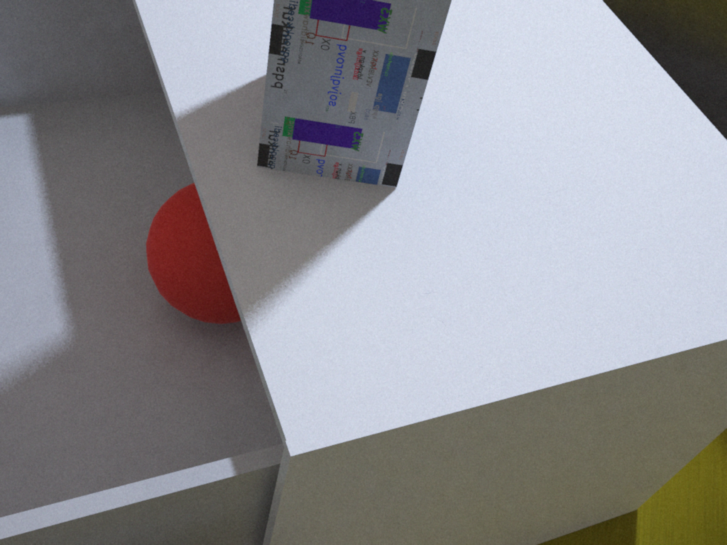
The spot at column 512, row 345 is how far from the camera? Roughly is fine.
0.34 m

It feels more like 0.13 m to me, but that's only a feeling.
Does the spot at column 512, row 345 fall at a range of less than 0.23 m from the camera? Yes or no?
no

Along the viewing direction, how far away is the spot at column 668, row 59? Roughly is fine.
0.98 m

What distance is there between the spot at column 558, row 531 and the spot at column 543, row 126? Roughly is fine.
0.29 m

